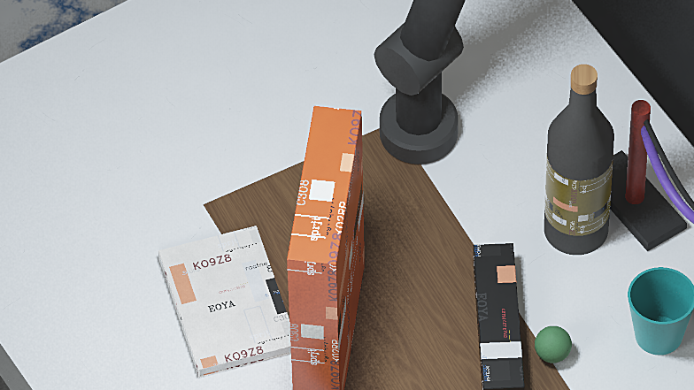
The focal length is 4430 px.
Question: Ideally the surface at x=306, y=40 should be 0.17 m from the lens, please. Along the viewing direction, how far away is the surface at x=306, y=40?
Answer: 5.35 m from the camera.

